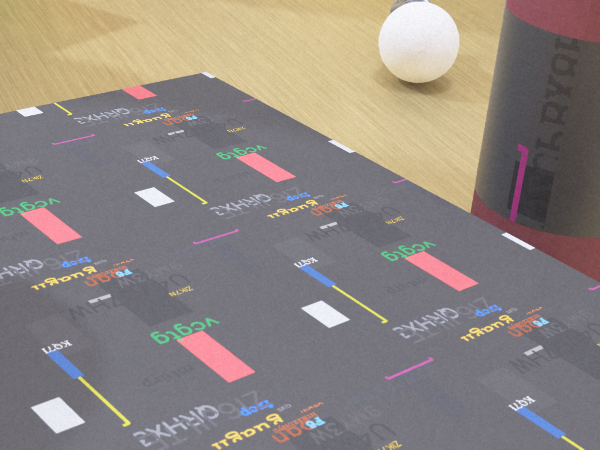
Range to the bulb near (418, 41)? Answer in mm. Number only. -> 414
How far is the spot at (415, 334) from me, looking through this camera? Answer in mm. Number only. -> 244
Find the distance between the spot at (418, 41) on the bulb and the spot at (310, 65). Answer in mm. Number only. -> 45
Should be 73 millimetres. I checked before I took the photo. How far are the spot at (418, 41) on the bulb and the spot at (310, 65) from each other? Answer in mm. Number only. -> 73
